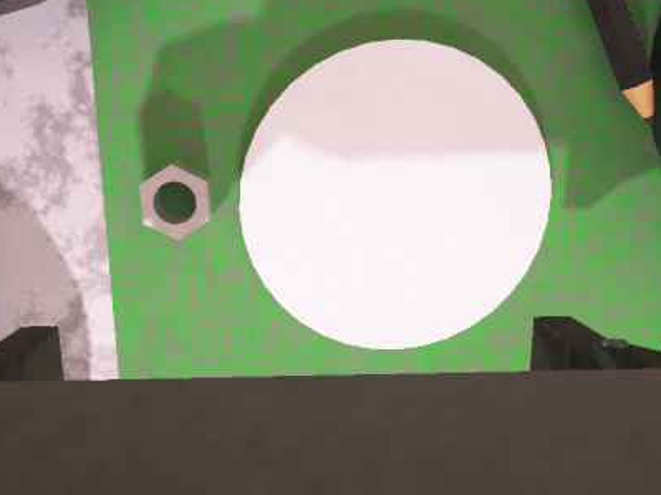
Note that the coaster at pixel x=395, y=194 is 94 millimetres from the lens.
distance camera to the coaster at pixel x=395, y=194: 94 millimetres
